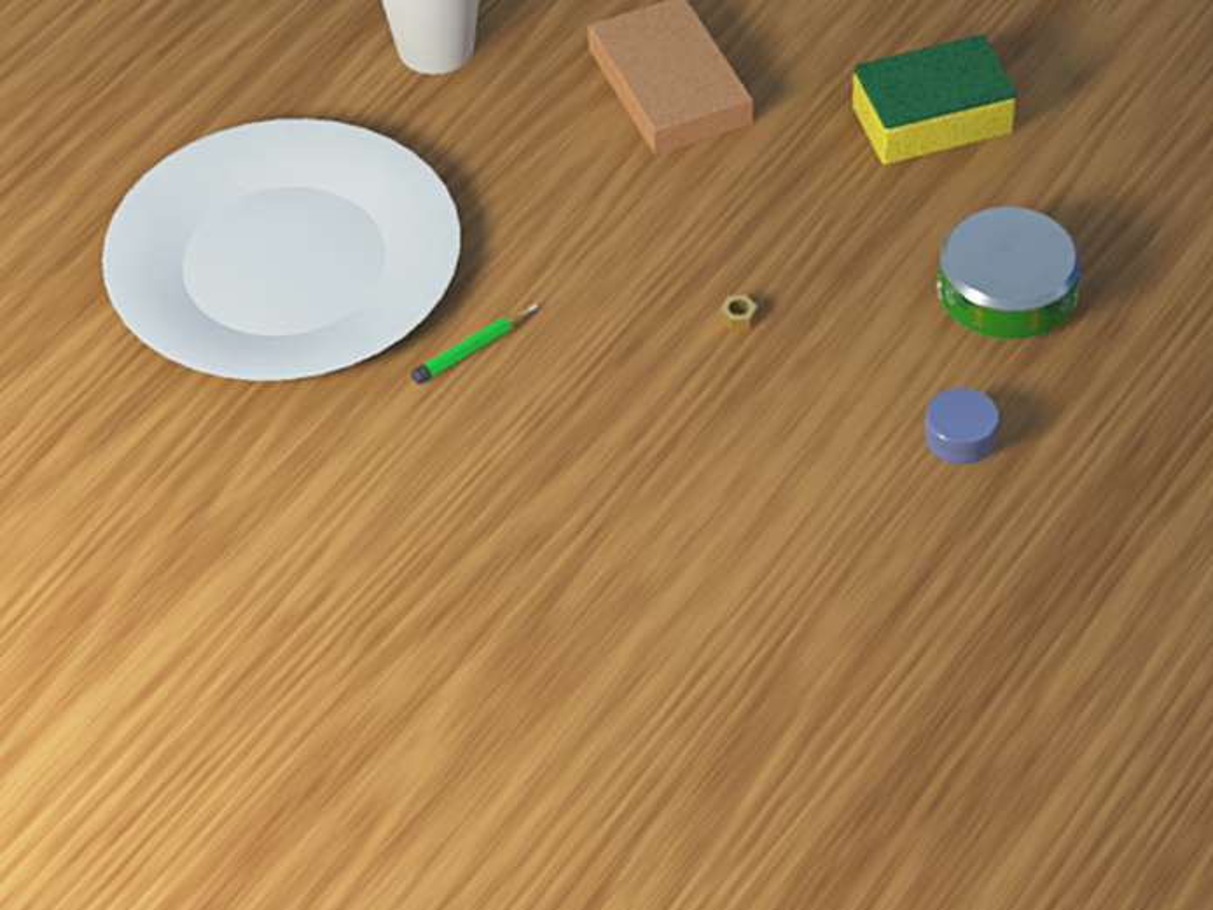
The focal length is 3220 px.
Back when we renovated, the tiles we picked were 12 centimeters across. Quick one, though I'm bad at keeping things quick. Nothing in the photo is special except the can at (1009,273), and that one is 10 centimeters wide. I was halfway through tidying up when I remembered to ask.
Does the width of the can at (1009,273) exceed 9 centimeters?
Yes.
